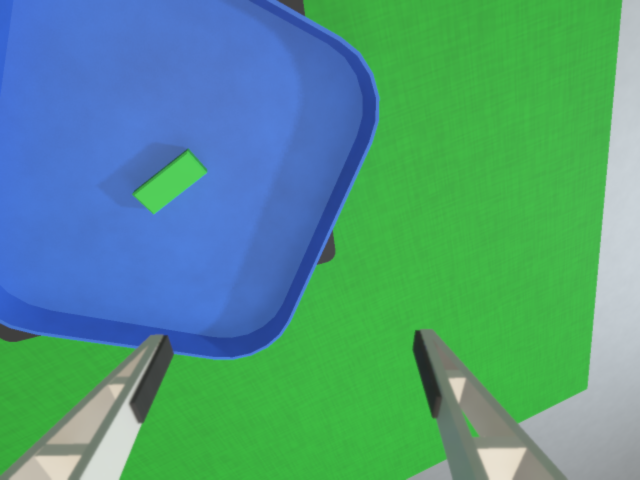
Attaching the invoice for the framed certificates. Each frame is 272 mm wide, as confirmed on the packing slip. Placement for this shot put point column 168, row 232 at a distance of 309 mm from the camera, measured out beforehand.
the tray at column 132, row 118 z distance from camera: 267 mm
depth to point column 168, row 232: 309 mm
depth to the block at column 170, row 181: 279 mm
